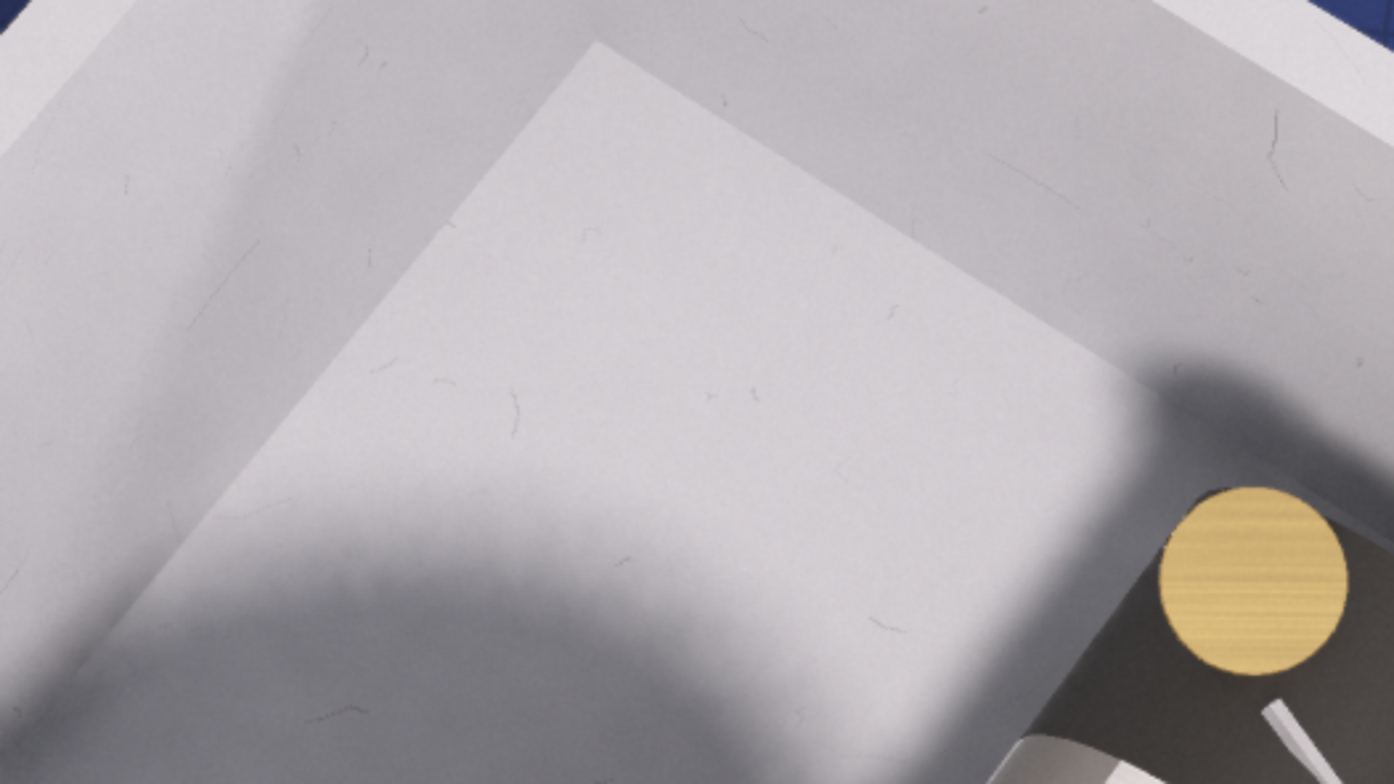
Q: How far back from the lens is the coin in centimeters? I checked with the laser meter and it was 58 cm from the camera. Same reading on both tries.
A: 58 cm
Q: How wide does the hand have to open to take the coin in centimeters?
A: 2.3 cm
